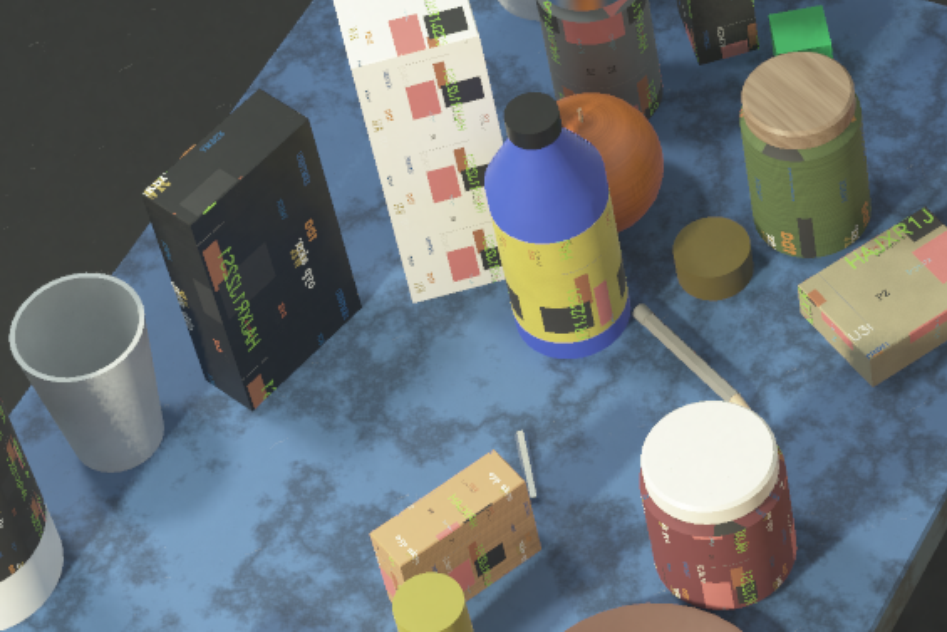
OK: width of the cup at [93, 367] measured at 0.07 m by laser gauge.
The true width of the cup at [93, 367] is 0.07 m.
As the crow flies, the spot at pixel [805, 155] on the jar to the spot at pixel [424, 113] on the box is 0.22 m.
